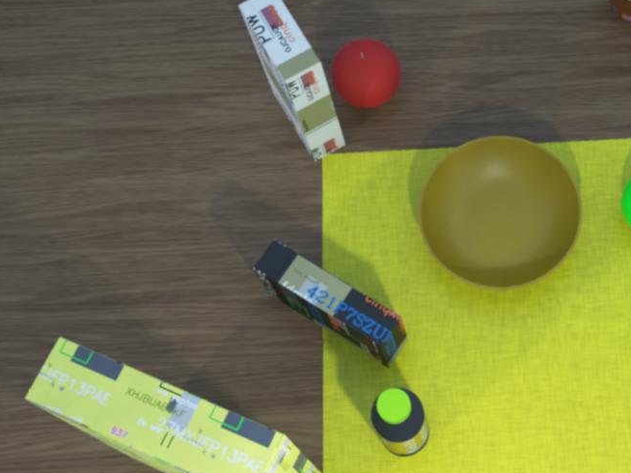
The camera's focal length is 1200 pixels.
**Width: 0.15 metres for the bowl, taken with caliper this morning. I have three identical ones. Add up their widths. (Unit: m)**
0.45 metres.

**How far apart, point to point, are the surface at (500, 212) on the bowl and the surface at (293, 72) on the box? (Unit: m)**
0.25 metres.

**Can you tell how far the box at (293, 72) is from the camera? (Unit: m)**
0.99 metres.

